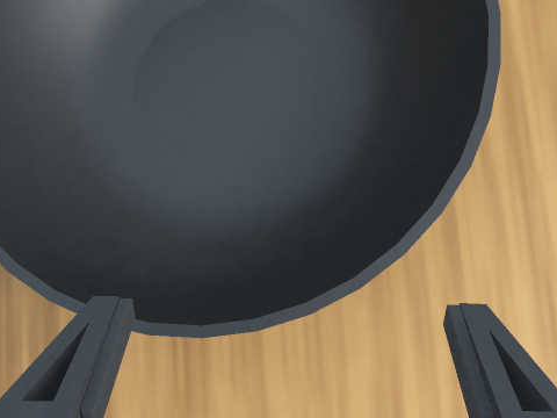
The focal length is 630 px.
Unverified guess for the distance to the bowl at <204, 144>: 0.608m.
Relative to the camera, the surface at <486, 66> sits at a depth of 0.154m.
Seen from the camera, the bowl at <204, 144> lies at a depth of 0.202m.
